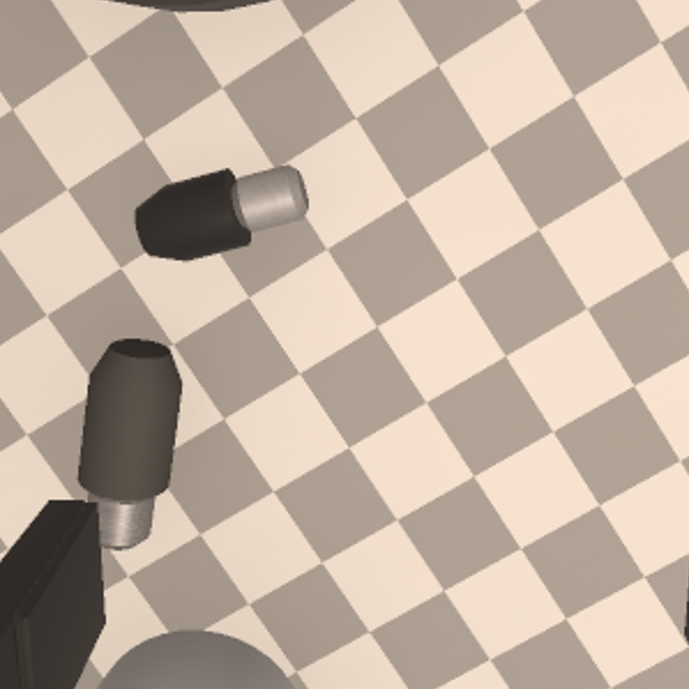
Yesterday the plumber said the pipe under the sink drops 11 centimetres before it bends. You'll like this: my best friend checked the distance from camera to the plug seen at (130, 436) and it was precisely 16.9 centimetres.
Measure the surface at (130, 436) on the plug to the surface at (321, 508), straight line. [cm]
I get 3.9 centimetres.
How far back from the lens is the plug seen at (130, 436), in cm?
That's given as 16.9 centimetres.
